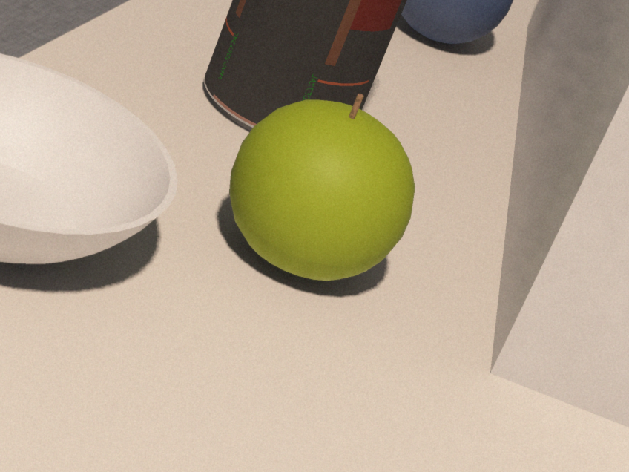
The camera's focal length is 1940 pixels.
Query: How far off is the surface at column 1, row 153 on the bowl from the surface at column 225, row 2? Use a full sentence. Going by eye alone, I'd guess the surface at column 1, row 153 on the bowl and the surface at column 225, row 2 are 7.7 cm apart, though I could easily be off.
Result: As the crow flies, the surface at column 1, row 153 on the bowl to the surface at column 225, row 2 is 25.7 cm.
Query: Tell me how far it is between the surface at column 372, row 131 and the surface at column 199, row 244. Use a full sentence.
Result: The distance from the surface at column 372, row 131 to the surface at column 199, row 244 is 8.3 cm.
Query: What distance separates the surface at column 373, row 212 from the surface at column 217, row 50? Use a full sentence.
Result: The 3D distance between the surface at column 373, row 212 and the surface at column 217, row 50 comes to 17.2 cm.
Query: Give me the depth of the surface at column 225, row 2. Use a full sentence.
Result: In camera coordinates, the surface at column 225, row 2 has a depth of 99.6 cm.
